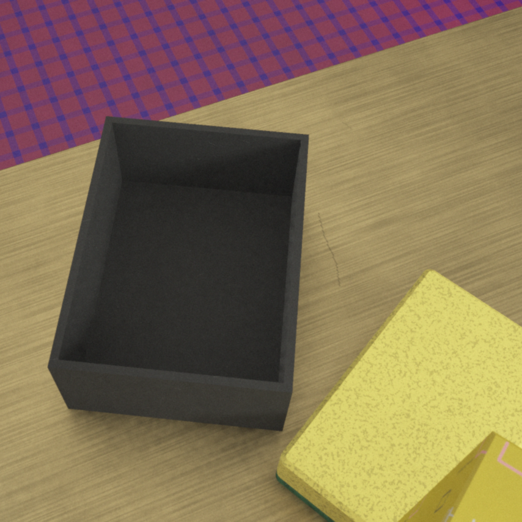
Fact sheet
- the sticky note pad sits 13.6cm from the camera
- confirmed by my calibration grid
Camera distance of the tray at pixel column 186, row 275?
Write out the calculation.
Real span ~ 12.9 cm
Endpoints: (165, 419), (196, 124)
Apparent span = sqrt((196 - 165)**2 + (419 - 124)**2) = 297 px
Focal length ~ 770 px
Depth = focal length * real span / apparent span = 770 * 12.9 / 297 = 33.4 cm
